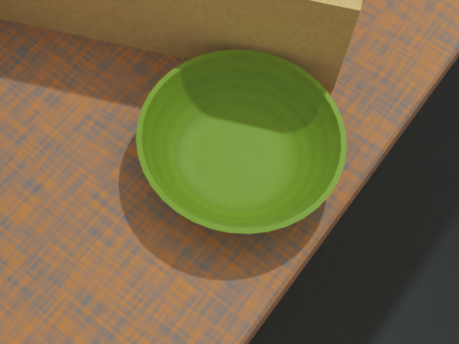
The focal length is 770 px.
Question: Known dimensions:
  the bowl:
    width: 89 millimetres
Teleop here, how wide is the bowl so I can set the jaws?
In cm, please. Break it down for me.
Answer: Real size = 8.9 cm (given)
No estimate is needed, so the answer is 8.9 cm.
